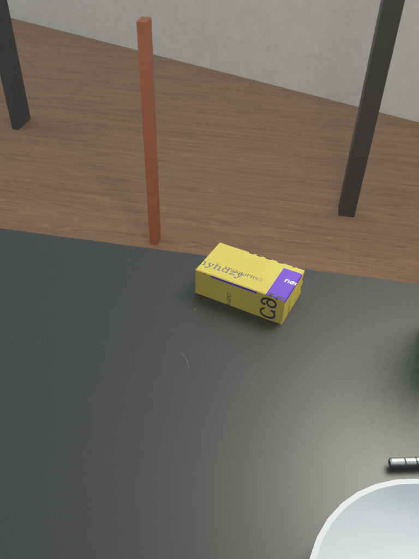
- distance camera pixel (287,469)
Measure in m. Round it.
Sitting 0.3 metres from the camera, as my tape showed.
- From what you told me, 0.3 metres.
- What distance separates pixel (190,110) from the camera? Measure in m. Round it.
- Depth: 2.74 metres.
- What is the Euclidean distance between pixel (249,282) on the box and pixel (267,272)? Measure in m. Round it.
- It comes to 0.02 metres.
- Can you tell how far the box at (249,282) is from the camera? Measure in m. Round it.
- The camera is 0.39 metres from the box at (249,282).
